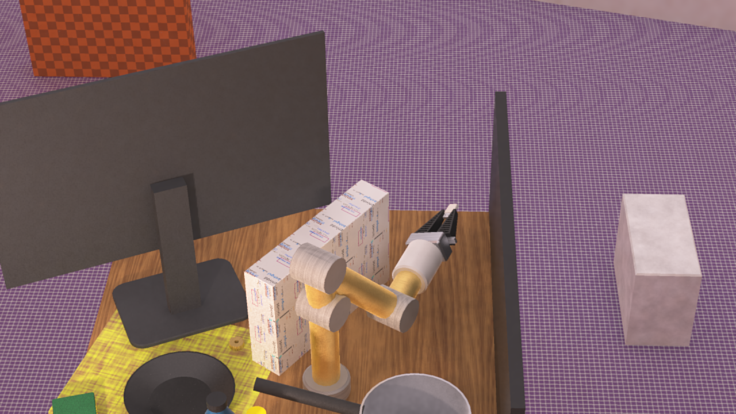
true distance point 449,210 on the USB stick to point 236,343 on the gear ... 0.44 metres
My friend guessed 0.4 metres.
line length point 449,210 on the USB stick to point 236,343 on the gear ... 0.44 metres
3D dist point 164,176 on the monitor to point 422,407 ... 0.56 metres
